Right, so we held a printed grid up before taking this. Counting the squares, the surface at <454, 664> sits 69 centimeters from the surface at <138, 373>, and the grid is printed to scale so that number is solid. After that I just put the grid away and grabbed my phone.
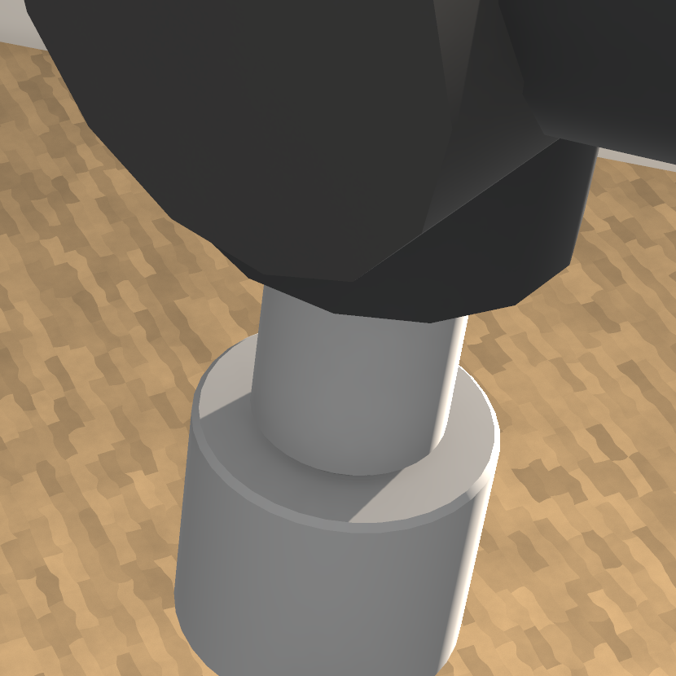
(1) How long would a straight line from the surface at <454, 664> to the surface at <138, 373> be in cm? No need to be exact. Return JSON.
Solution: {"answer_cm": 69}
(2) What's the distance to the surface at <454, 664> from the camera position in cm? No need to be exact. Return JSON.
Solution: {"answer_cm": 271}
